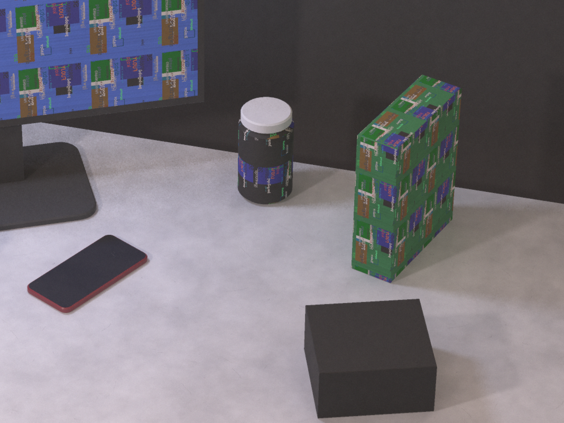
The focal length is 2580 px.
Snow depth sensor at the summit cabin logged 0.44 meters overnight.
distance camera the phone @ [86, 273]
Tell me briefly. Estimated at 3.21 meters.
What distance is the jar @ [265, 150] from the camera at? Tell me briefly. Looks like 3.29 meters.
